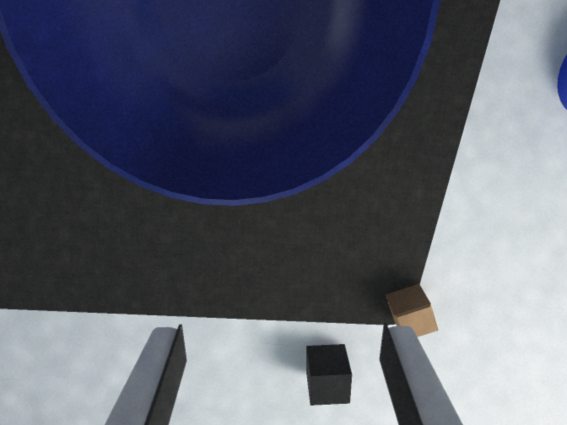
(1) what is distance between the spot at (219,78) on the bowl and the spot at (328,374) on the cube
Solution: ~20.9 centimeters
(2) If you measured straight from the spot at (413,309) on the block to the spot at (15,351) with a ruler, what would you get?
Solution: That's roughly 29 centimeters.
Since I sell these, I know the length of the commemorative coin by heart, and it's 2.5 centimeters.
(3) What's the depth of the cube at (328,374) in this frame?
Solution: It's 28.6 centimeters away.
